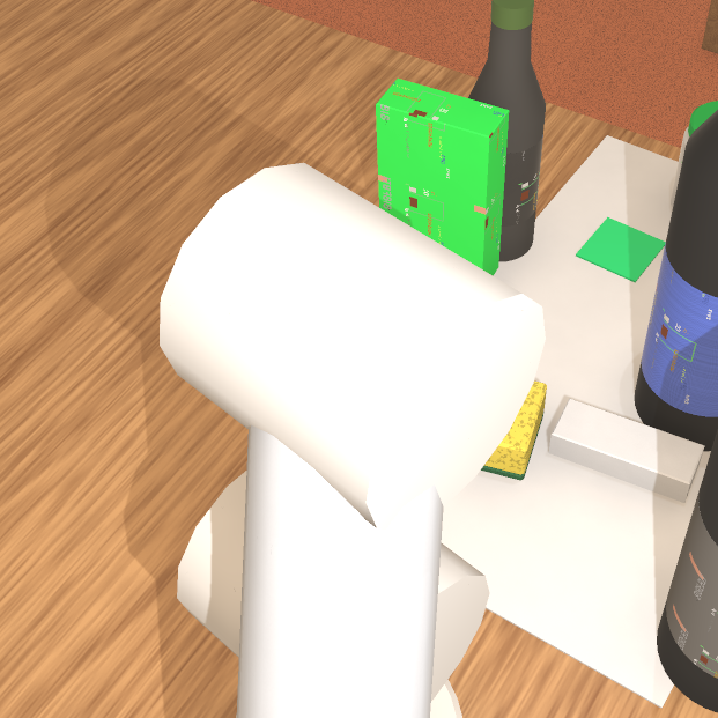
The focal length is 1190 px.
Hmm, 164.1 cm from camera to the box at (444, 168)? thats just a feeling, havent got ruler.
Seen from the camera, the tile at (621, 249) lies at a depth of 98 cm.
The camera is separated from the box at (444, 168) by 87.4 cm.
